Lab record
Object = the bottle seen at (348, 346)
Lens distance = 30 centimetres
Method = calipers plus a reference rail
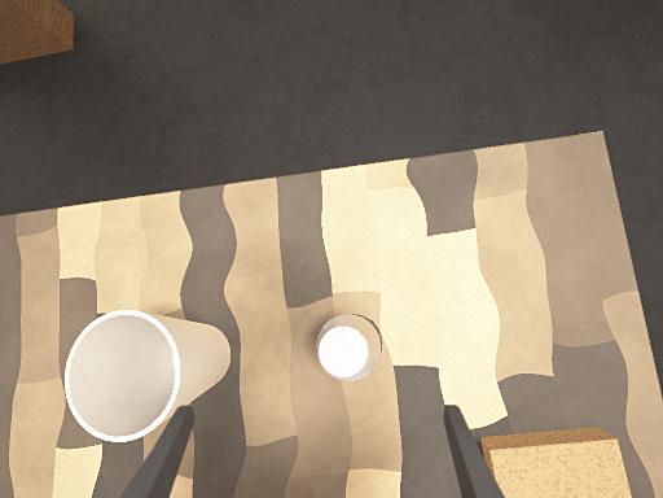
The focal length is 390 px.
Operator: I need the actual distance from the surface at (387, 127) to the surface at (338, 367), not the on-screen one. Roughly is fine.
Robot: approximately 129 centimetres
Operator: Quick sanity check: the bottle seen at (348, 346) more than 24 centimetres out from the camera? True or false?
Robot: true
